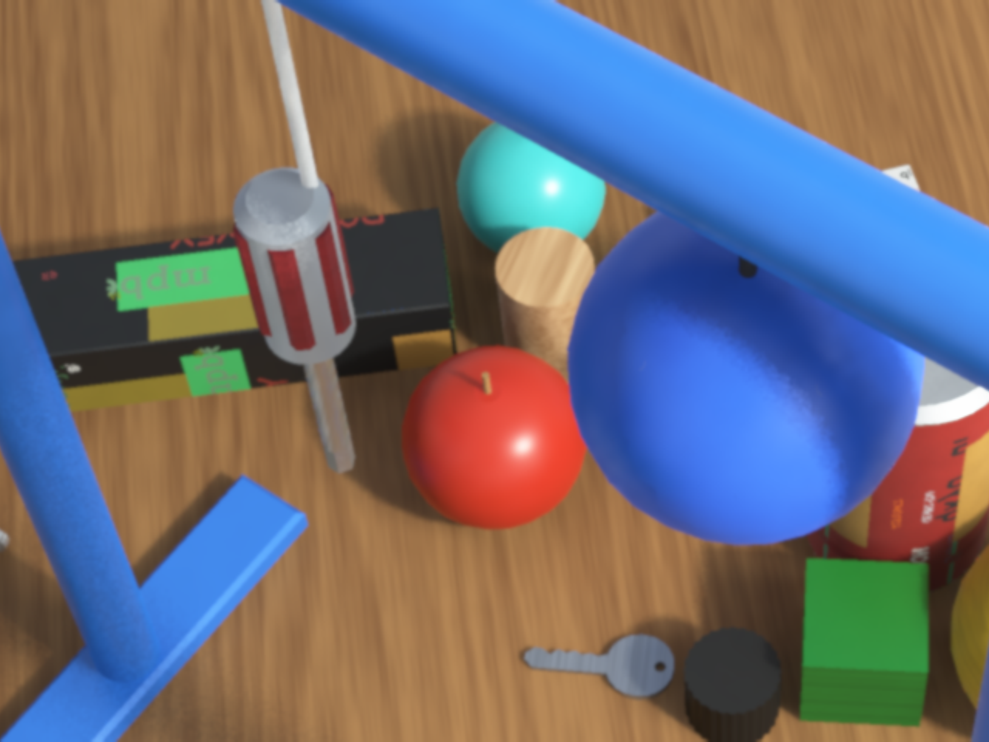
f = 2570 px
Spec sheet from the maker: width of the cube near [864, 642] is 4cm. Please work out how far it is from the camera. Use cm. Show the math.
True size = 4.0 cm, as given
Edge pixels: (802, 640), (926, 645)
Apparent size = sqrt((926 - 802)**2 + (645 - 640)**2) = 124 px
Distance from the camera = focal length * true size / apparent size = 2570 * 4.0 / 124 = 82.9 cm
